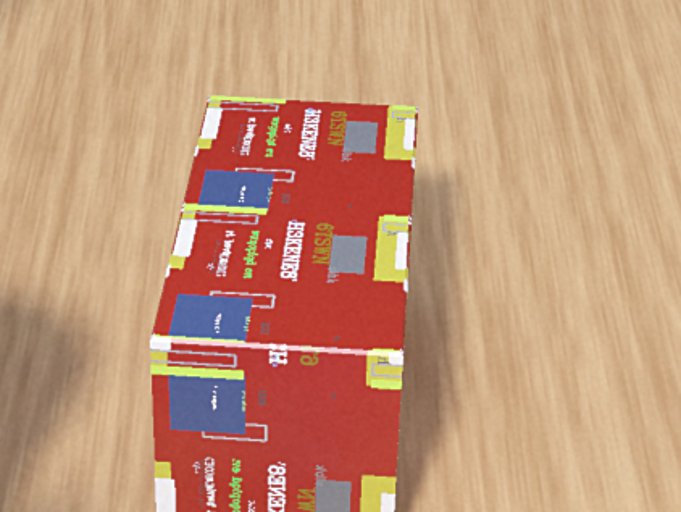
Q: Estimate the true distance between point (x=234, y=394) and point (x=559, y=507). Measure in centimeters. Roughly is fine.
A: 11 cm
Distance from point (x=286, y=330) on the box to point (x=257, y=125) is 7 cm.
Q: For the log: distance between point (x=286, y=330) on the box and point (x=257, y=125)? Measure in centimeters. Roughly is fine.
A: 7 cm
